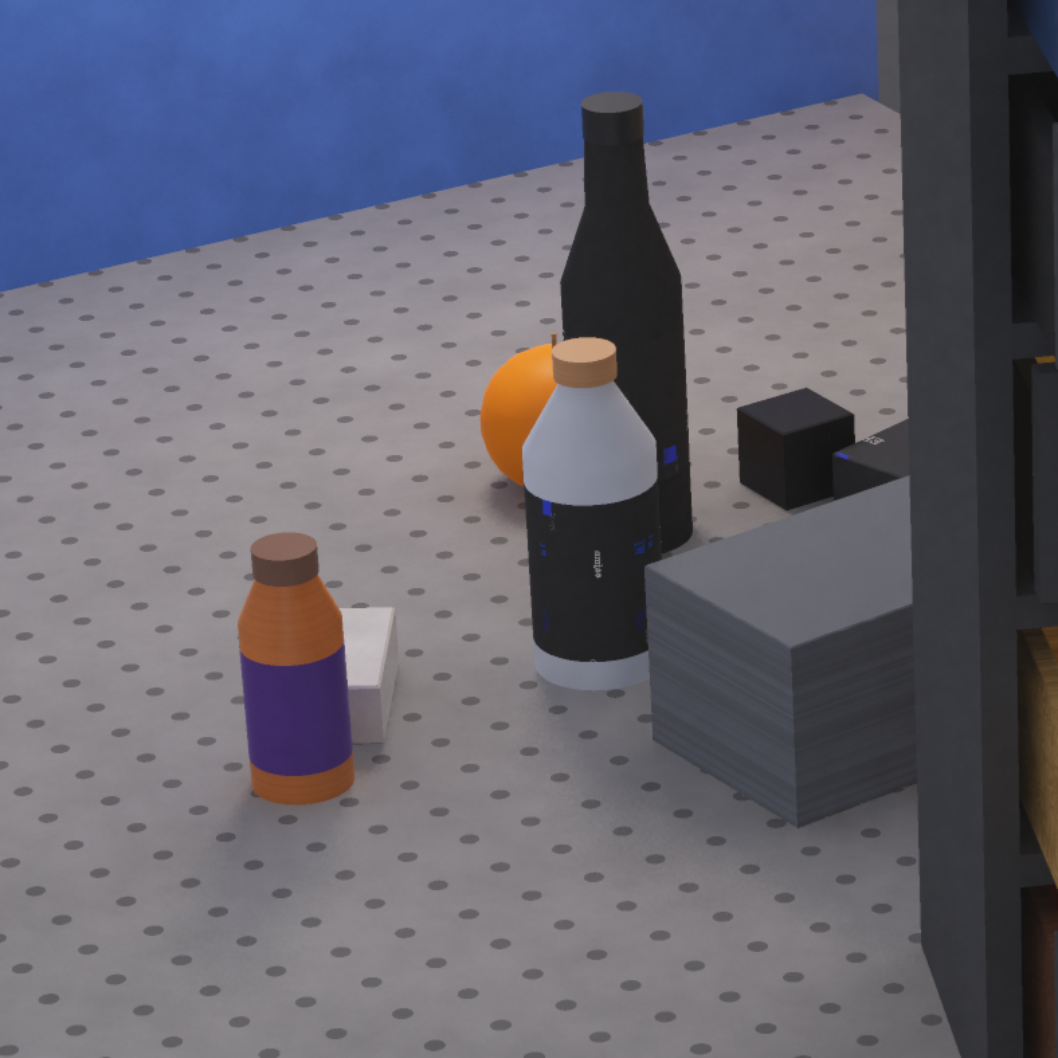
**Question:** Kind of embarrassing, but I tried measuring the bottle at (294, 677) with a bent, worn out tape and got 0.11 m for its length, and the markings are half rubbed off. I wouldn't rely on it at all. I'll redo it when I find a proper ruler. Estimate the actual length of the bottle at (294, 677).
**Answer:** About 0.13 m.

